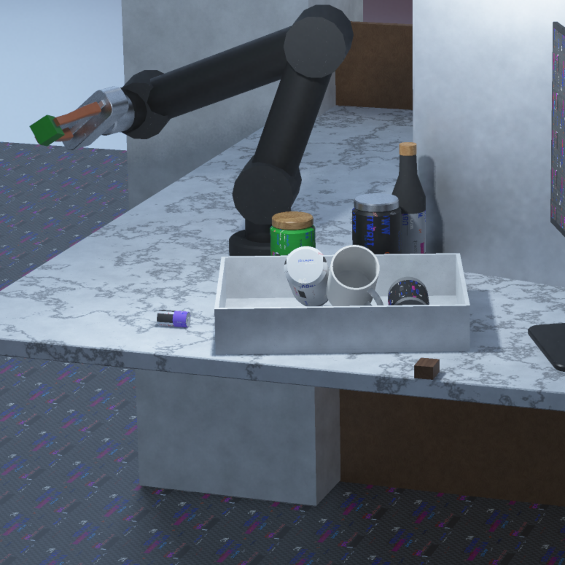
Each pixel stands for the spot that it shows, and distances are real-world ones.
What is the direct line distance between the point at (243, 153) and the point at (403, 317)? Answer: About 1.38 meters.
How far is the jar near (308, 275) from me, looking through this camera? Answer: About 4.04 meters.
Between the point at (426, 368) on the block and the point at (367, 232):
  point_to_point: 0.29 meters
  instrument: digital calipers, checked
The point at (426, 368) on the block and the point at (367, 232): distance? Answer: 0.29 meters.
